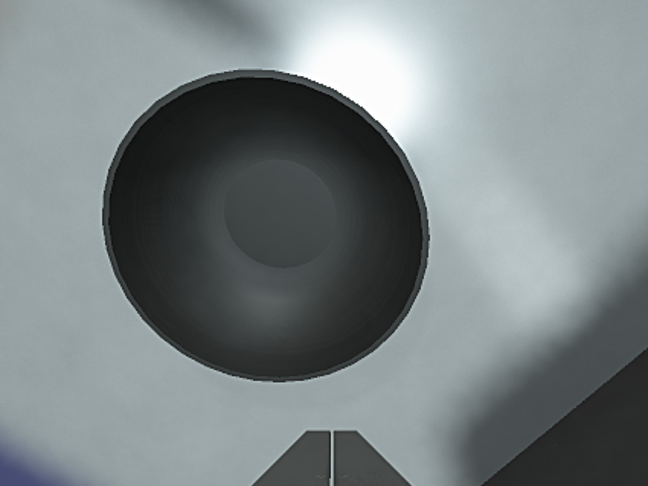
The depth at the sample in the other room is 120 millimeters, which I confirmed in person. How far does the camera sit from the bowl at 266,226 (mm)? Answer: Close to 277 millimeters.
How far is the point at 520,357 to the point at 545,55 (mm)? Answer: 165 millimeters or so.
